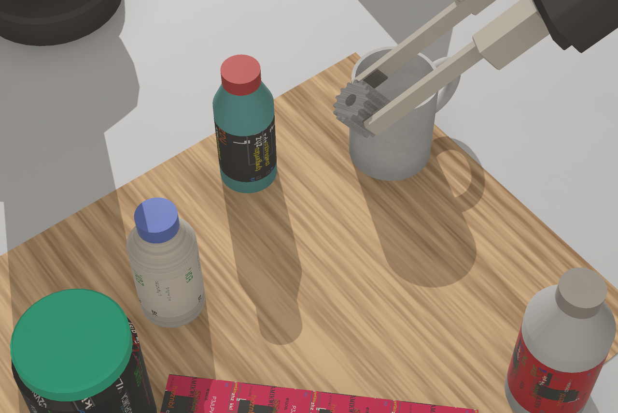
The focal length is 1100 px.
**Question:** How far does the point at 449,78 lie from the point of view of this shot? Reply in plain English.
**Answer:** Approximately 63.5cm.

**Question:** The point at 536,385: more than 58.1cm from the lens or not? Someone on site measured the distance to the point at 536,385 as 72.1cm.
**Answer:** Yes.

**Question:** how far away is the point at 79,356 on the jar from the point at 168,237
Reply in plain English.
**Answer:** 11.4cm

